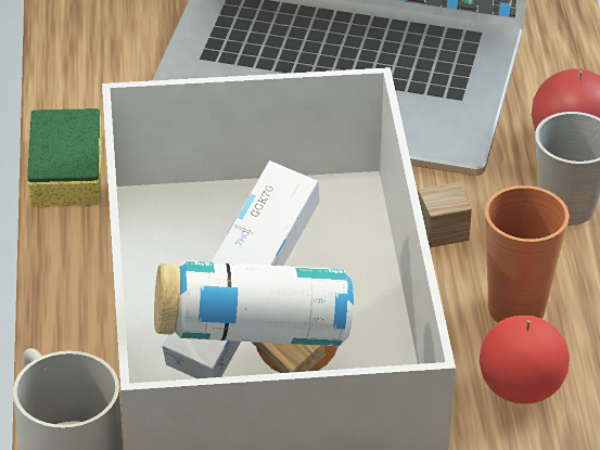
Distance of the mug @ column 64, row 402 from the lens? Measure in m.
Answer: 1.82 meters.
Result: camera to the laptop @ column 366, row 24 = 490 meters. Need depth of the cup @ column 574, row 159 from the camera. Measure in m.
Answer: 2.05 meters.
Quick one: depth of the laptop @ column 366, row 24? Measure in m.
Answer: That 490 meters doesn't fit this picture. I'd estimate 2.24 meters.
